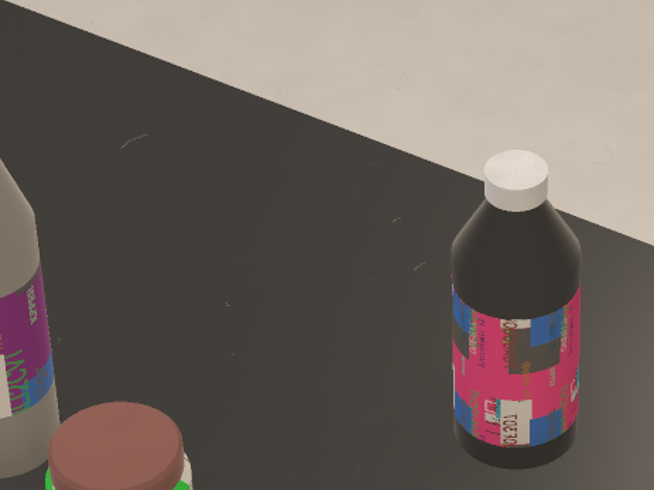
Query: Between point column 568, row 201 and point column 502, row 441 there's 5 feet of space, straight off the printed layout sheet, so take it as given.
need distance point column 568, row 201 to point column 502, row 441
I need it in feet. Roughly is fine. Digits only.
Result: 5
